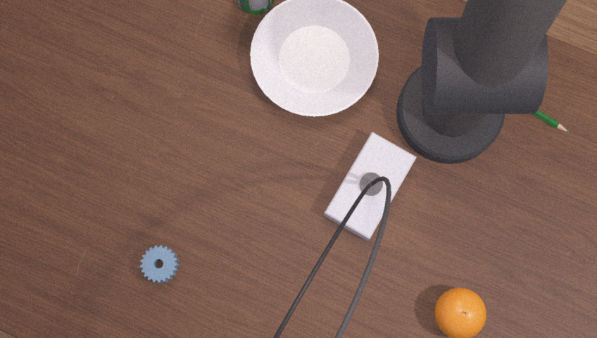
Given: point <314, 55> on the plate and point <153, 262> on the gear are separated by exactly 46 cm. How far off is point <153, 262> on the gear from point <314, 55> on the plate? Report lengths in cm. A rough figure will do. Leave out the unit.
46
